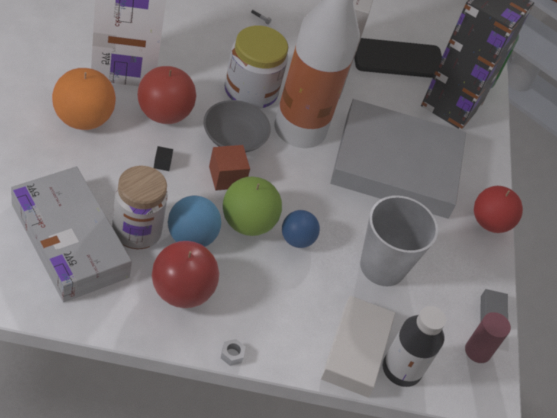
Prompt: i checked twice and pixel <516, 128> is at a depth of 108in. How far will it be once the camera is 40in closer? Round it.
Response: 68in

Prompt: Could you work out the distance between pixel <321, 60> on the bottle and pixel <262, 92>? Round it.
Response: 6in

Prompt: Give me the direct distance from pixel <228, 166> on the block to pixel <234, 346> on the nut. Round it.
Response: 10in

